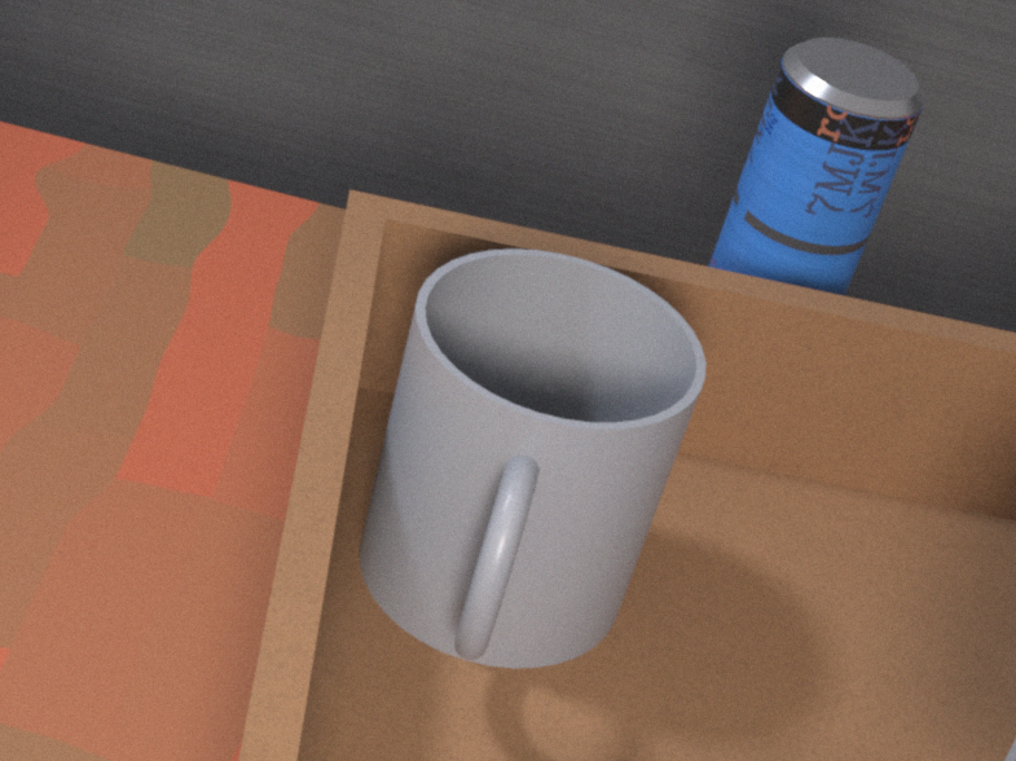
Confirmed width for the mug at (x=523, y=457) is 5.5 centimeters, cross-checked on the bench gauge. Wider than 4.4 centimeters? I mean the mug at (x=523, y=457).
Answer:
Yes.
